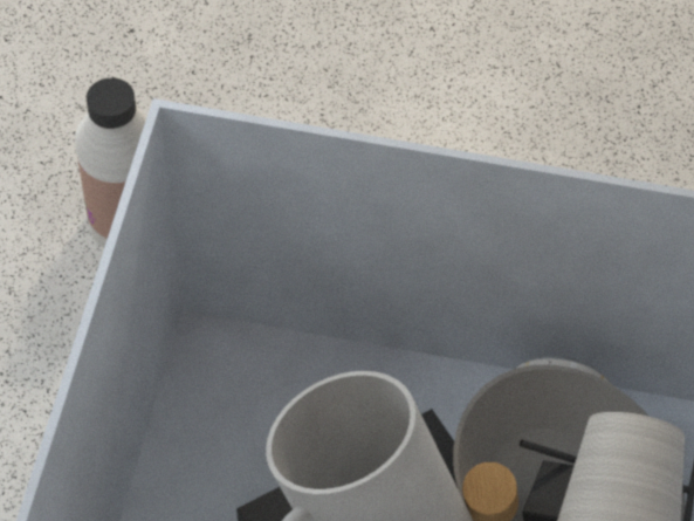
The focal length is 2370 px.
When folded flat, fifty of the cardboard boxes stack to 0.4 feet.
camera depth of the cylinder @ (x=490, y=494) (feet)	4.3
